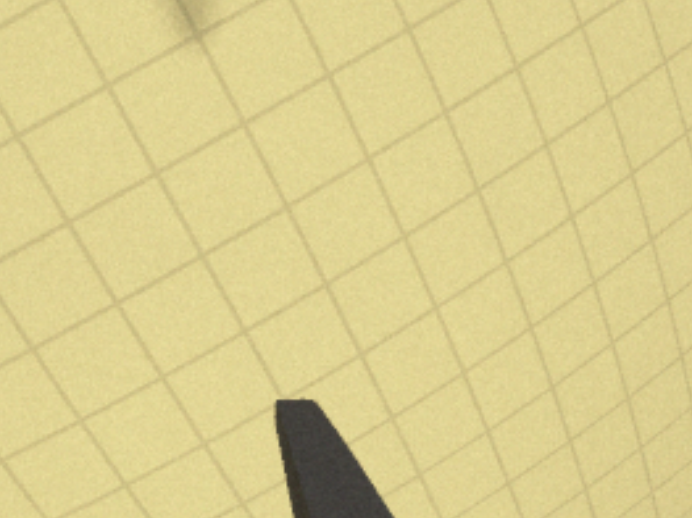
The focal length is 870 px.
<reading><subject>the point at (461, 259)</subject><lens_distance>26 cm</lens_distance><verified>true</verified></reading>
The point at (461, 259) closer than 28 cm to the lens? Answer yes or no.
yes
